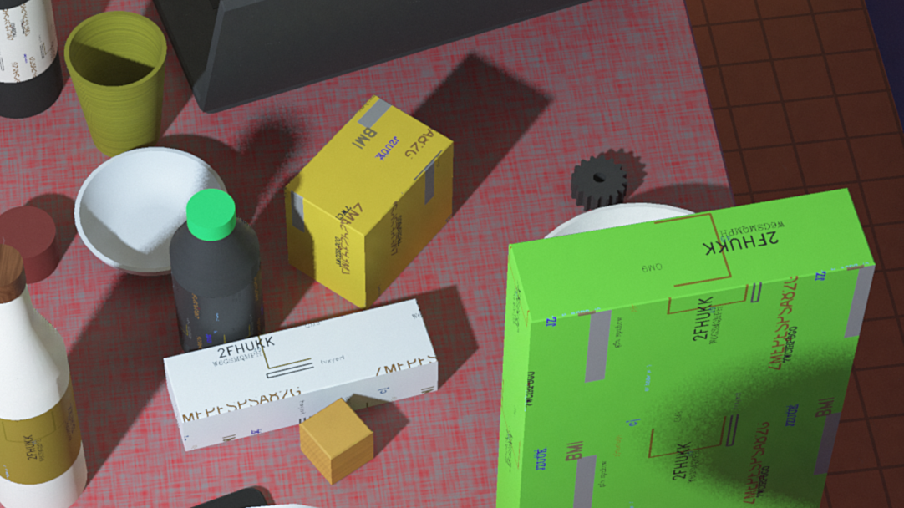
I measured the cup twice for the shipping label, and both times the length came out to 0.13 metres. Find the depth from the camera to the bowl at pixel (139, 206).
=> 2.66 metres.
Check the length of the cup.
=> 0.13 metres.
